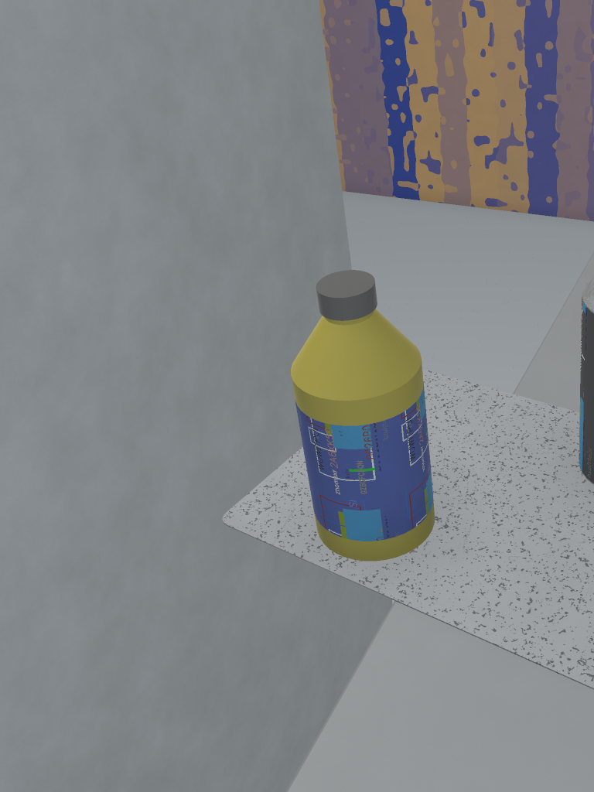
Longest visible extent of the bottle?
Estimated 0.164 m.
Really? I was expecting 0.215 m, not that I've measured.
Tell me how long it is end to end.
0.164 m.
